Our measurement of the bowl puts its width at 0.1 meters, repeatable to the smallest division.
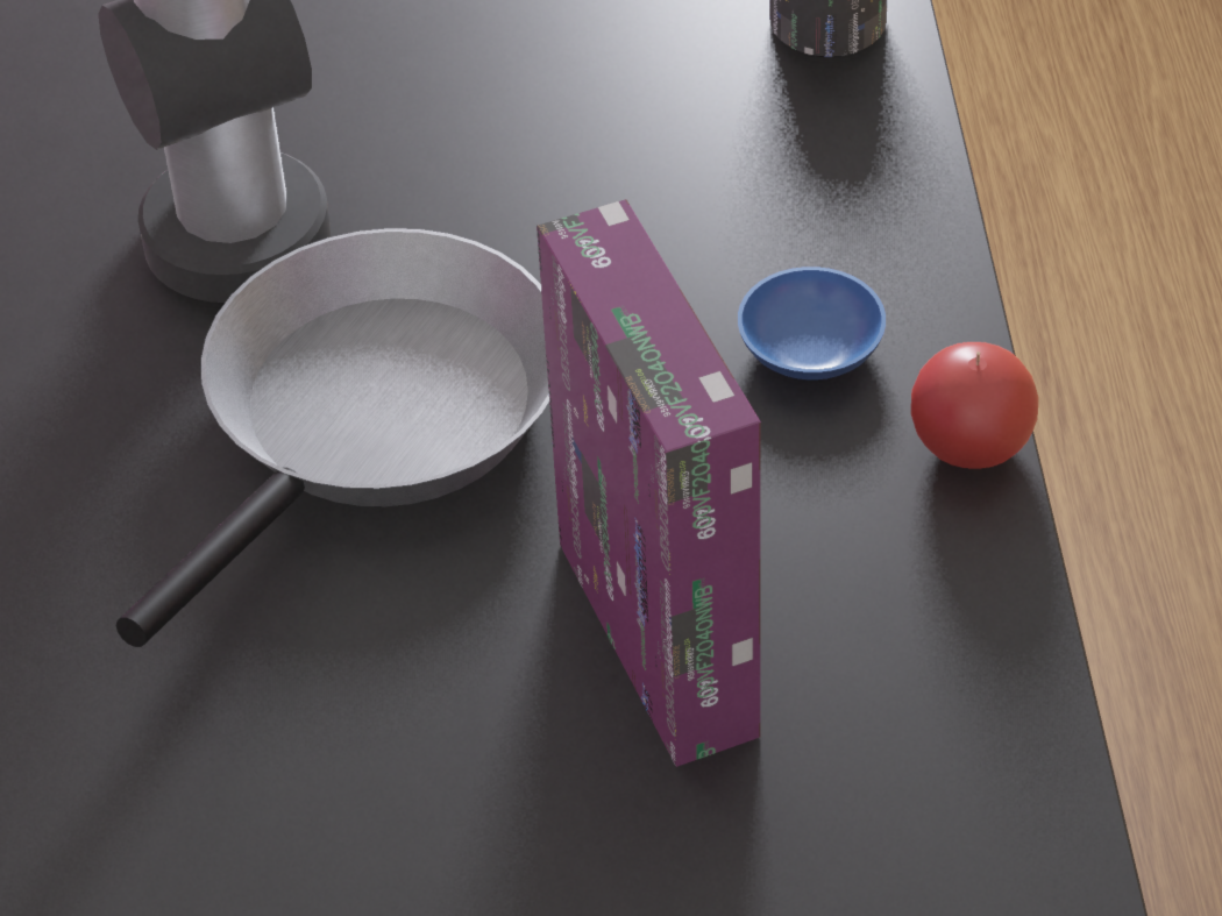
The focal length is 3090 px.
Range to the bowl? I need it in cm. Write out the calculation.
Physical span = 10.0 cm (from the question)
Edge pixels: (738, 322), (885, 322)
Apparent span = 885 - 738 = 147 px
Distance = focal length * physical span / apparent span = 3090 * 10.0 / 147 = 210.2 cm
